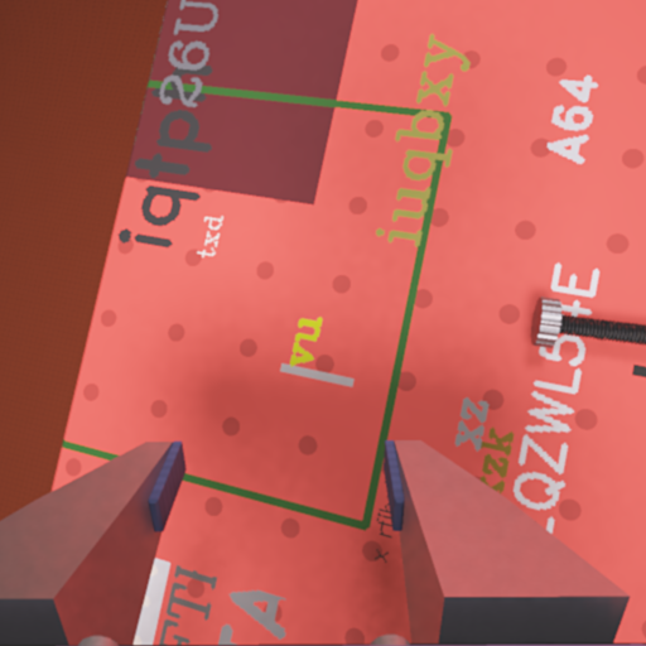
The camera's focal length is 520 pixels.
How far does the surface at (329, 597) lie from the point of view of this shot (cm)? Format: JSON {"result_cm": 15.8}
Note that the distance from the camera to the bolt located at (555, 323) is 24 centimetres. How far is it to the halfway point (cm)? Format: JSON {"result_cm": 12}
